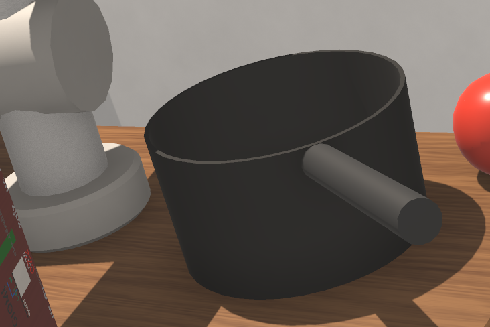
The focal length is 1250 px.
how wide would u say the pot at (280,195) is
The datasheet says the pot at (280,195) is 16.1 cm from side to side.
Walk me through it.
True span = 16.1 cm (your figure)
No estimate is needed, so the answer is 16.1 cm.
